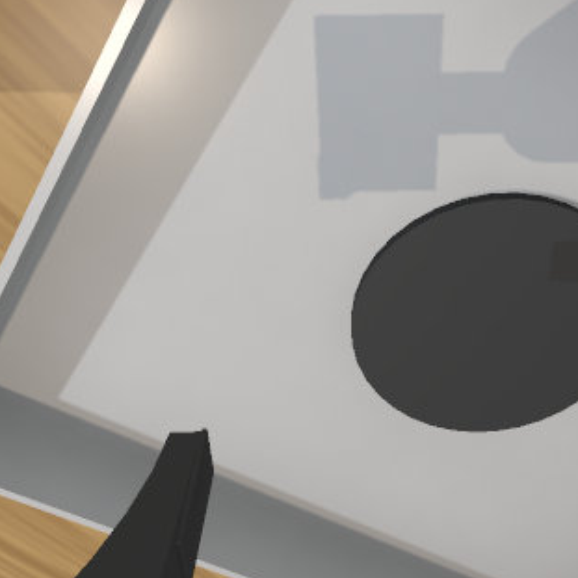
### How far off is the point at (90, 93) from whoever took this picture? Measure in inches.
6.4 inches

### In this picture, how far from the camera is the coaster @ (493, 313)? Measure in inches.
8.7 inches

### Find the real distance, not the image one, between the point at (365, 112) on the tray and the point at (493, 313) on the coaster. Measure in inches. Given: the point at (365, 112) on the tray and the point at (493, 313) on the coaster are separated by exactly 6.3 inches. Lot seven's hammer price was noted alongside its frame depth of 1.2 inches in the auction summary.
6.3 inches

